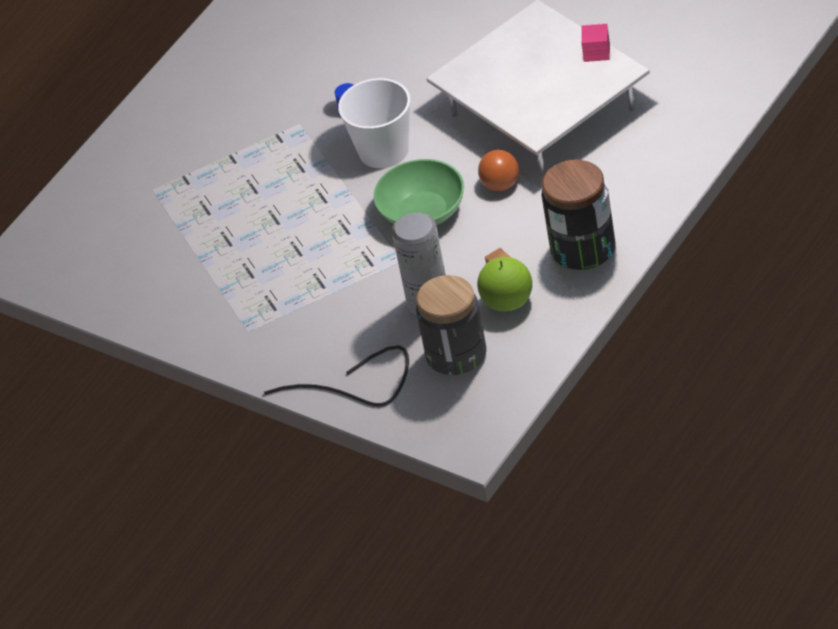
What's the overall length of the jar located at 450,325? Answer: 12 cm.
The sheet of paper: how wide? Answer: 21 cm.
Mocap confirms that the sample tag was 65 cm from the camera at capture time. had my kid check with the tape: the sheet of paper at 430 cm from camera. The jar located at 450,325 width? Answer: 7 cm.
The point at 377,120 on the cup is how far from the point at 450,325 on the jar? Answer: 44 cm.
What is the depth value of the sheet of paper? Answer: 430 cm.
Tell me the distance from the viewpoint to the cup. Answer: 437 cm.
